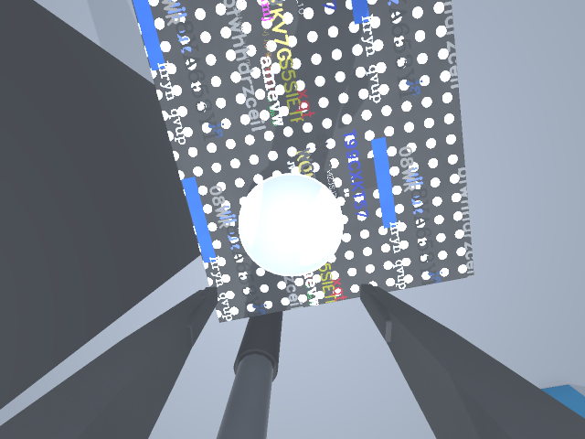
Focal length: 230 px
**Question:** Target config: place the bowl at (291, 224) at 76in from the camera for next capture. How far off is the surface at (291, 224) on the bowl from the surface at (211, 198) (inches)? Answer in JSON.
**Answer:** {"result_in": 6.2}

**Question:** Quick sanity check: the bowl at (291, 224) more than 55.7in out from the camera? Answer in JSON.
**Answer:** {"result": false}

